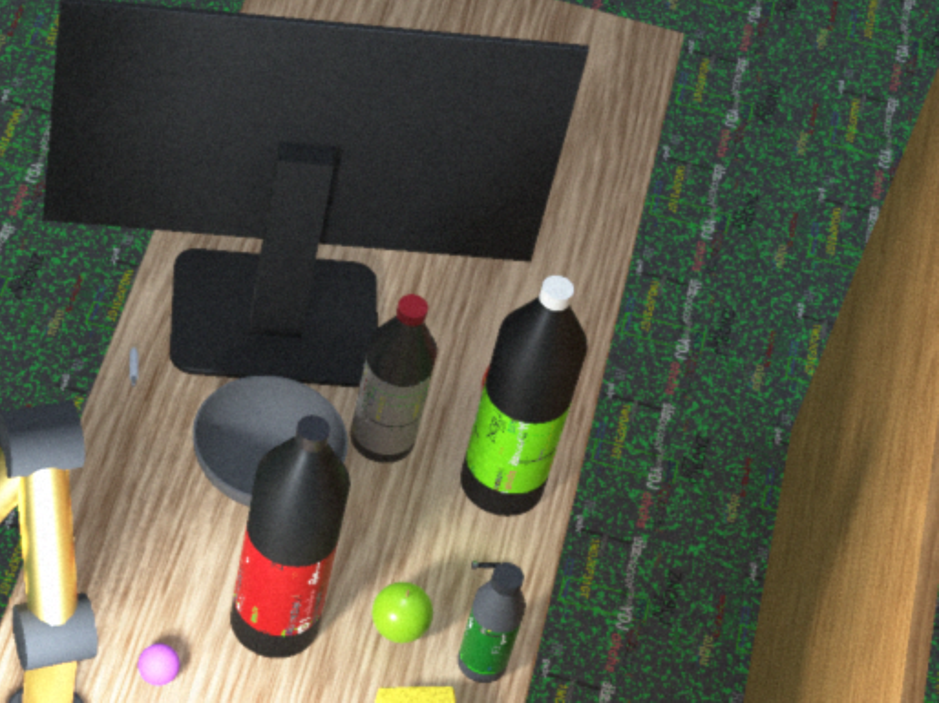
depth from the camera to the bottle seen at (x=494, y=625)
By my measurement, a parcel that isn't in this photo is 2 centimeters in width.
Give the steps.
Physical size ≈ 4.7 cm
Edge pixels: (470, 615), (518, 630)
Size in the image = √((518 − 470)² + (630 − 615)²) = 50 px
Focal length ≈ 2920 px
Distance = focal length × physical size ÷ size in the image = 2920 × 4.7 ÷ 50 = 274.5 cm
